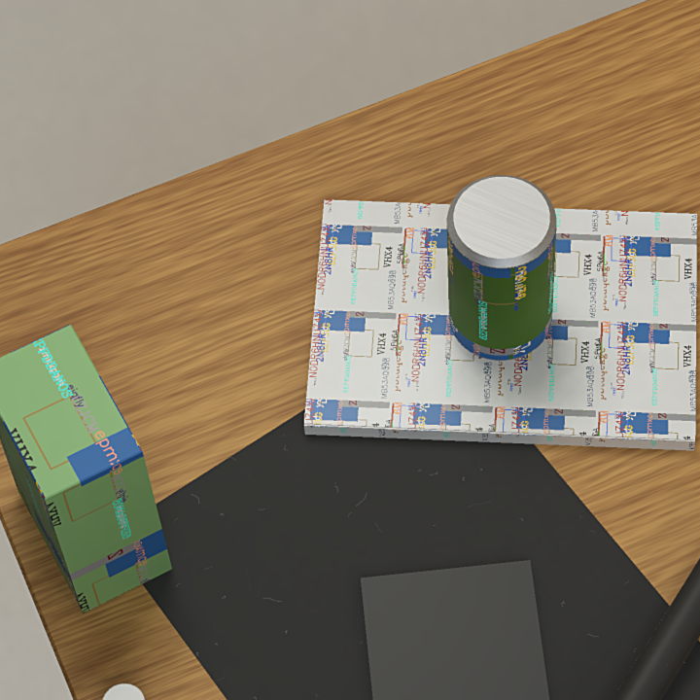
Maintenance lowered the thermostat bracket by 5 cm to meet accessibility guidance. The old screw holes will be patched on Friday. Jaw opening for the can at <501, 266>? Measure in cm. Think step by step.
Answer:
Distance ≈ 156.7 cm
Opposite edges: (448, 267), (553, 267)
Apparent size = 553 - 448 = 105 px
Focal length ≈ 2590 px
Physical size = distance * apparent size / focal length = 156.7 * 105 / 2590 = 6.4 cm
